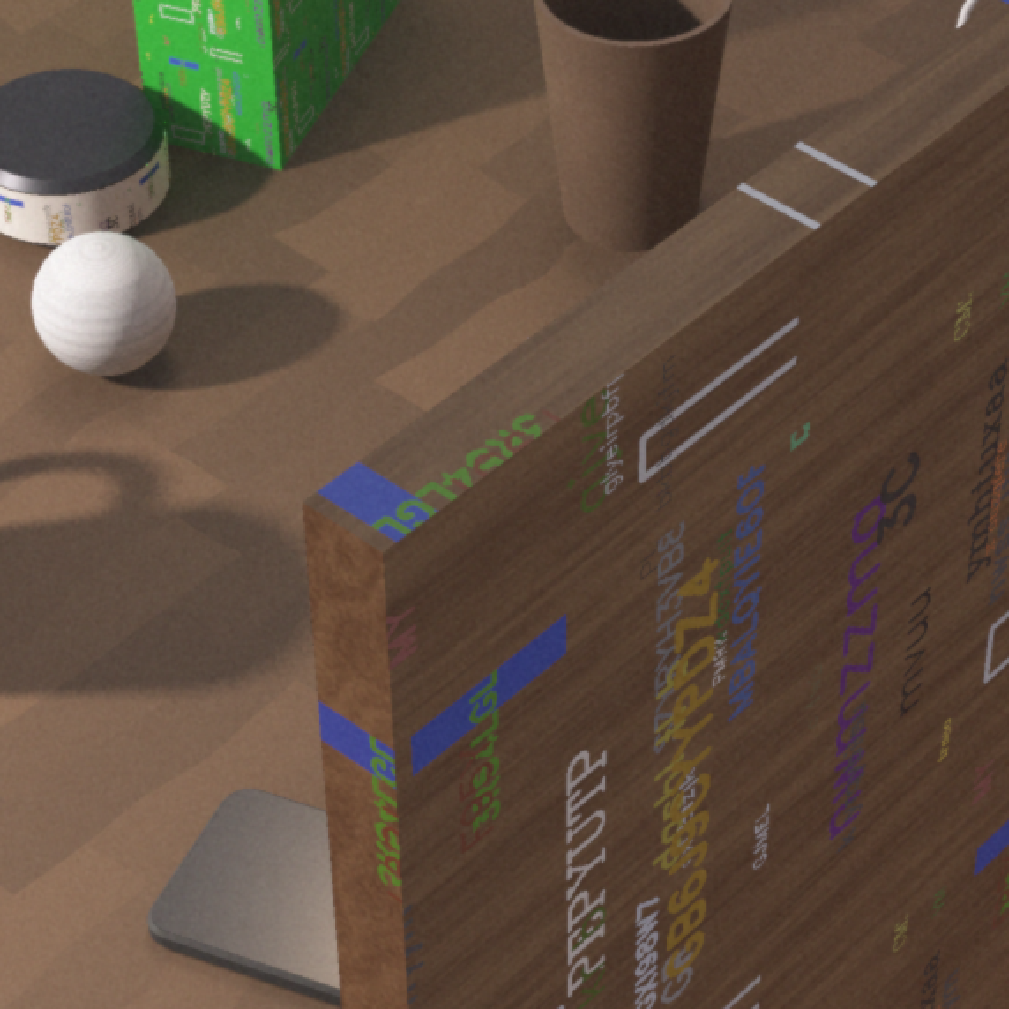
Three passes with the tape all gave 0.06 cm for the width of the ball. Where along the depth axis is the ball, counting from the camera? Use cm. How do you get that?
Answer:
0.06 cm can't be right, so I'll go by the picture.
True size ≈ 5.5 cm
Opposite edges: (32, 303), (175, 303)
Size in the image = 175 - 32 = 143 px
Focal length ≈ 3520 px
Distance from the camera = focal length · true size / size in the image = 3520 · 5.5 / 143 = 135.4 cm
